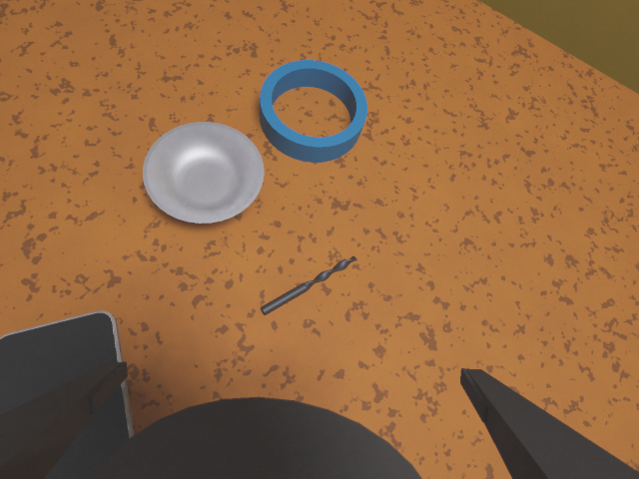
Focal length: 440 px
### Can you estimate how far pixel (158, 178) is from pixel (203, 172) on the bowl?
roughly 1.4 inches

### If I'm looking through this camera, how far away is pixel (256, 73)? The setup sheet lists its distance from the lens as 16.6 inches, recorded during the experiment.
16.6 inches

